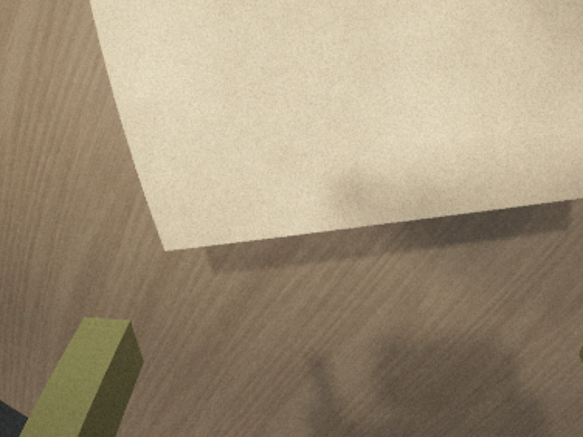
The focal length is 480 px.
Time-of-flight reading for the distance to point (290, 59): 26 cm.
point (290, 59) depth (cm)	26
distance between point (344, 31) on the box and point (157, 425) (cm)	53.3
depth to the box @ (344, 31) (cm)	24.9
